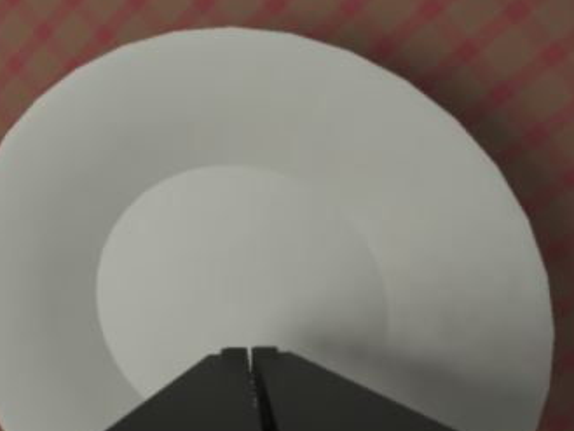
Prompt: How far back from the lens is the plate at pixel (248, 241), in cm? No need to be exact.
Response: It's roughly 14 cm from the lens.

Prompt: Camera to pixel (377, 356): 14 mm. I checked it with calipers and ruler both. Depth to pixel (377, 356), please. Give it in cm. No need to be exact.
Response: It looks closer to 14 cm, so I'd double-check that 14 mm.

